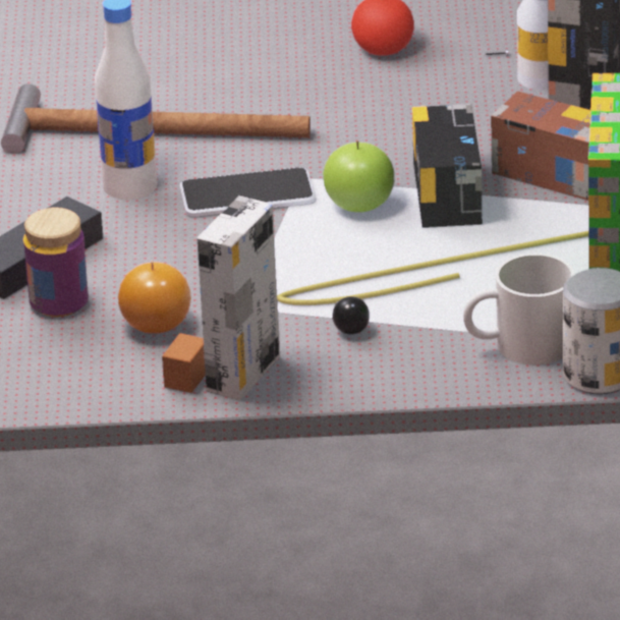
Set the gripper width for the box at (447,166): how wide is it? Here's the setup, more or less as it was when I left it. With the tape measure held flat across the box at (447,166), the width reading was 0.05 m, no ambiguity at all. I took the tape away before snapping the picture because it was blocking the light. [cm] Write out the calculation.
Real span = 5.0 cm (as stated)
Answer: 5.0 cm
